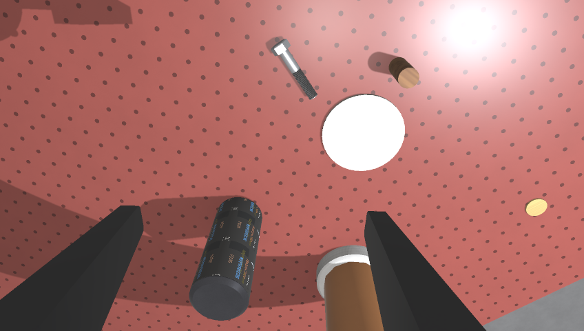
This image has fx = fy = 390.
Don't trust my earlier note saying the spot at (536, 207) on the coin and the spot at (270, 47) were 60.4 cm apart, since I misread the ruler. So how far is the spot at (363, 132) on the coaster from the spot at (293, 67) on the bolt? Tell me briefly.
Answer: About 10 cm, straight-line.
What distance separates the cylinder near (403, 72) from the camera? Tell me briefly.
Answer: Somewhere near 33.5 cm.
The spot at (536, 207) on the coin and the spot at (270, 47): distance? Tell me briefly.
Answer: Around 34.4 cm, point to point.
